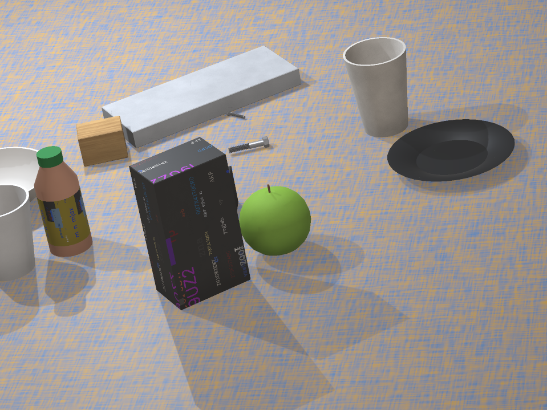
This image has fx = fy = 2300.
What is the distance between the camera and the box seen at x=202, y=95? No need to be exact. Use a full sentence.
The range from the camera to the box seen at x=202, y=95 is 3 m.

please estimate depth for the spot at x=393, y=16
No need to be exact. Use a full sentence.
Measured from the camera, the spot at x=393, y=16 is 3.2 m away.

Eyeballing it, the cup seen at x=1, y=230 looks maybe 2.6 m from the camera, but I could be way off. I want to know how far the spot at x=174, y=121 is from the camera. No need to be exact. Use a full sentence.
The camera sees the spot at x=174, y=121 at a depth of 3 m.

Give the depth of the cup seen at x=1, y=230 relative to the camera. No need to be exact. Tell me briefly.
The depth at the cup seen at x=1, y=230 is 2.7 m.

